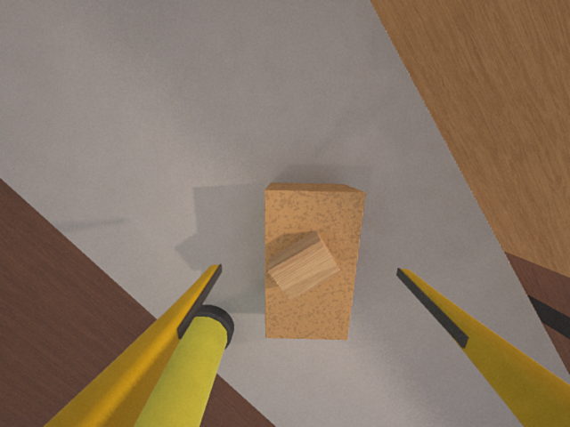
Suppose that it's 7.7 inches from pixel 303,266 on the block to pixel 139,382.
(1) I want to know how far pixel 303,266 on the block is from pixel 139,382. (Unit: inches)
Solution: I get 7.7 inches.
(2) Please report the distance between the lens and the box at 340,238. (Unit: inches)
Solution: That's 10.6 inches.
